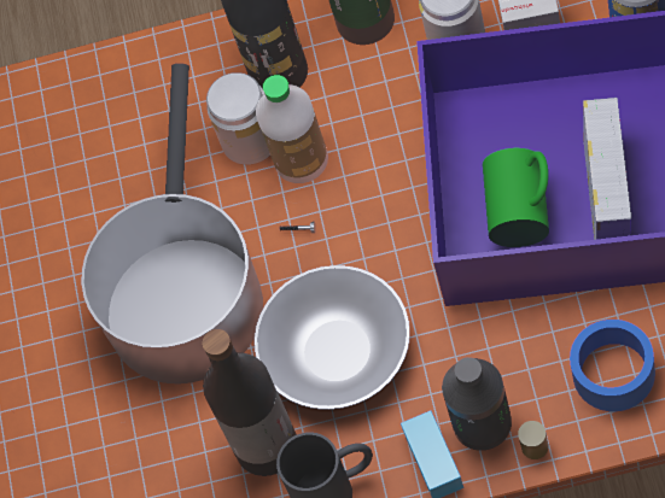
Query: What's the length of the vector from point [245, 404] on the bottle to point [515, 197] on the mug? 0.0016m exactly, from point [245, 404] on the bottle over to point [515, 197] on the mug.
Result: It looks closer to 0.44m, so I'd double-check that 0.0016m.
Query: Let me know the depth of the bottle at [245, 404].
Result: Its depth is about 2.69m.
